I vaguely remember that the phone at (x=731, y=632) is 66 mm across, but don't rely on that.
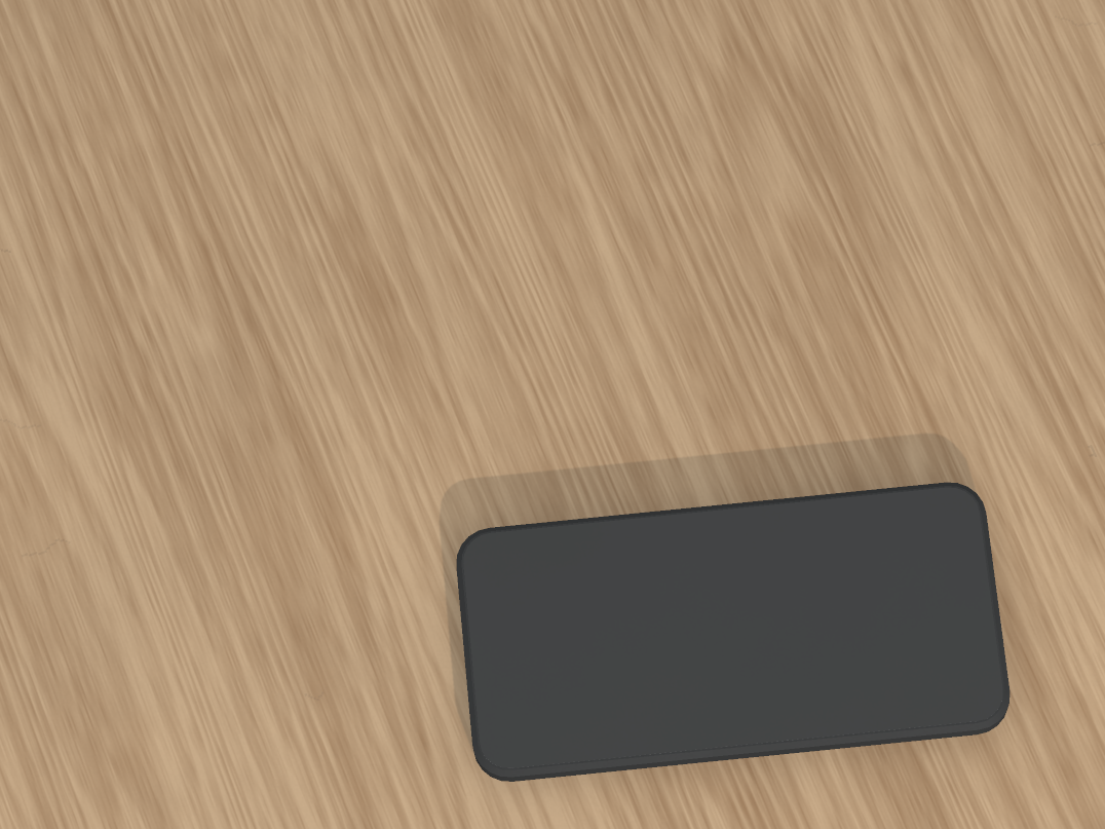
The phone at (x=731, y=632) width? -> approximately 69 mm
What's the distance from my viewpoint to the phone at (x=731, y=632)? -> approximately 1155 mm
